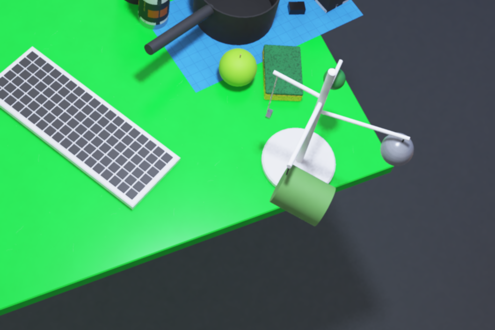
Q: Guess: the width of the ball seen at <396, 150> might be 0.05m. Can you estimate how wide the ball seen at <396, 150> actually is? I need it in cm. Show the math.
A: Depth ≈ 153.1 cm
Endpoints: (380, 148), (412, 154)
Size in pixels = √((412 − 380)² + (154 − 148)²) = 33 px
Focal length ≈ 920 px
Real size = depth × size in pixels ÷ focal length = 153.1 × 33 ÷ 920 = 5.5 cm
